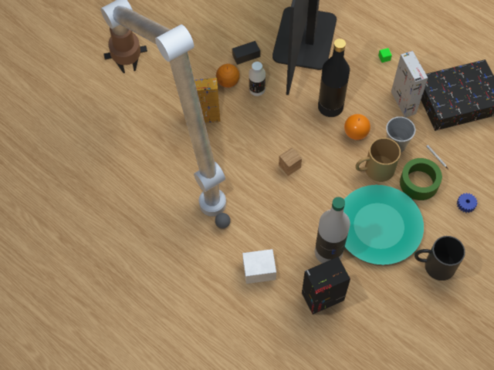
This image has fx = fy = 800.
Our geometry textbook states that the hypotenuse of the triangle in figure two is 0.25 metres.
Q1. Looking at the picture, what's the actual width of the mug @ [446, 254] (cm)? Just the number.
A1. 12

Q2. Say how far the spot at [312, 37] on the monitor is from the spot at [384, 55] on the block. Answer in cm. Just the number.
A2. 22

